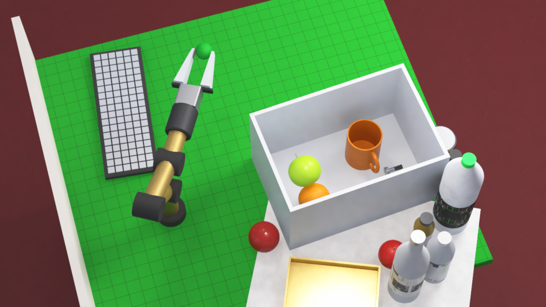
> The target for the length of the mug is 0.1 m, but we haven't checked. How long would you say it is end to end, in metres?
0.12 m
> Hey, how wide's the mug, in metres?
0.08 m
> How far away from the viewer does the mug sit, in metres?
2.78 m
